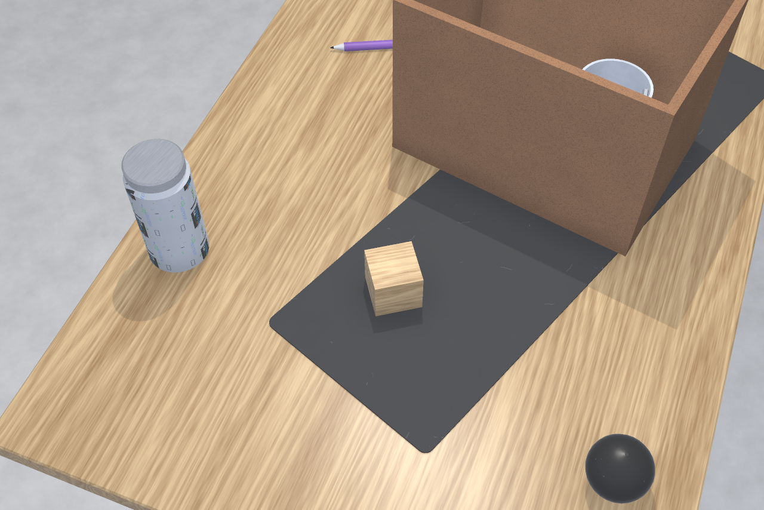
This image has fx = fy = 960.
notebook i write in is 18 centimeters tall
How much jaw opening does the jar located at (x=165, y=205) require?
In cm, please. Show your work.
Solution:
Distance from the camera ~ 96.4 cm
Edge pixels: (135, 216), (196, 194)
Apparent size = sqrt((196 - 135)**2 + (216 - 194)**2) = 65 px
Actual size = distance from the camera * apparent size / focal length = 96.4 * 65 / 960 = 6.5 cm
